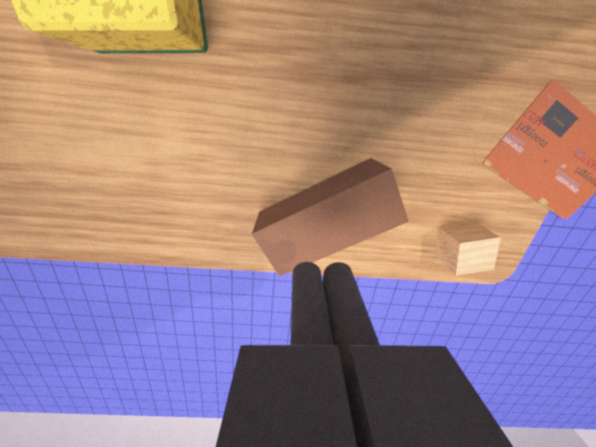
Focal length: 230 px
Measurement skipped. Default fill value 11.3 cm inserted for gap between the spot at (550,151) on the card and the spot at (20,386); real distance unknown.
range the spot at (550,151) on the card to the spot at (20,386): 49.7 cm
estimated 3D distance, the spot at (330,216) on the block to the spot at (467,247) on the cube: 9.5 cm
